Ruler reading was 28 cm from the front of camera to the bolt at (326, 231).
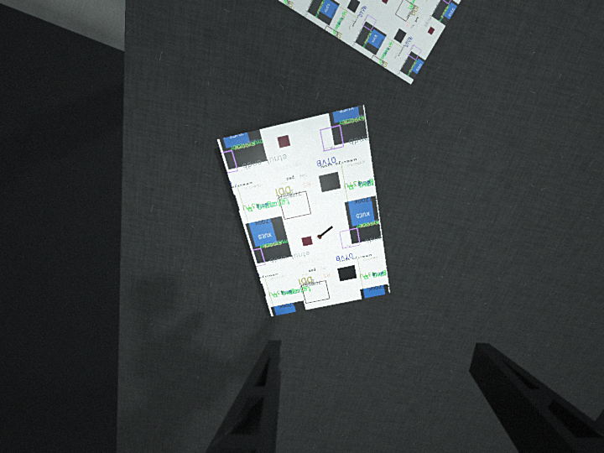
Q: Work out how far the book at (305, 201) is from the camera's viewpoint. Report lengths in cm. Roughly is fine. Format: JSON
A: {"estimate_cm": 27}
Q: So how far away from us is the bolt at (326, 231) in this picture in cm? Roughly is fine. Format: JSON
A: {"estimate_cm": 28}
